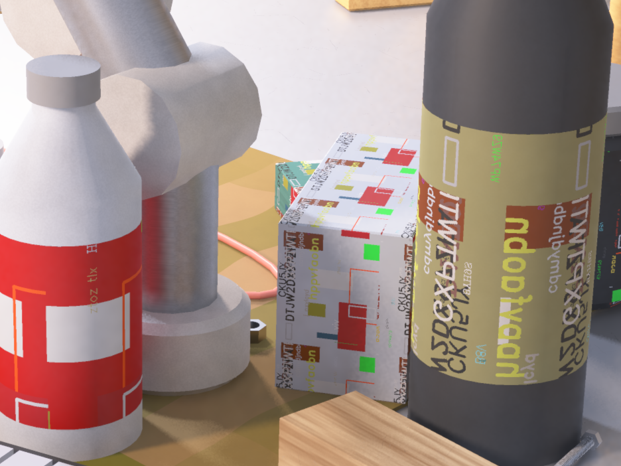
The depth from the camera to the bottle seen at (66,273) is 89.7 cm.
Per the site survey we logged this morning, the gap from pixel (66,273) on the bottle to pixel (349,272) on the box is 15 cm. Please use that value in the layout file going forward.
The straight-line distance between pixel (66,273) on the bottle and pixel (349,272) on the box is 15 cm.
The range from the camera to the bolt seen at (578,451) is 103.6 cm.
